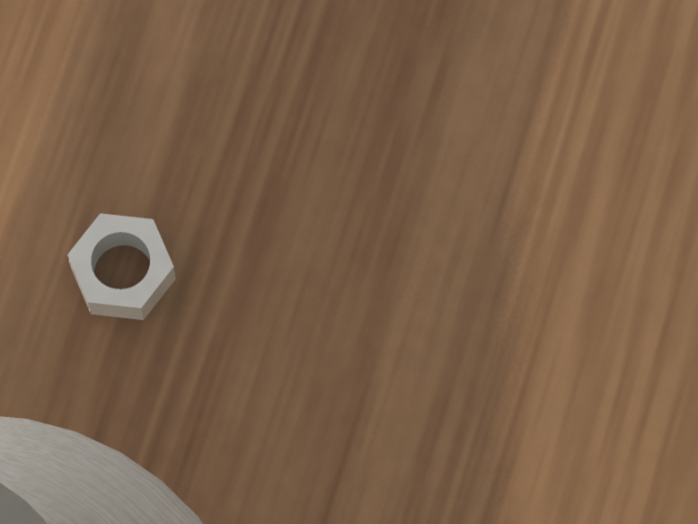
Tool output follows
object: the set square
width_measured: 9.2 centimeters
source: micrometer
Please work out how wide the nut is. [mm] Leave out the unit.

13

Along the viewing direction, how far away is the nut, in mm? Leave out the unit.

488

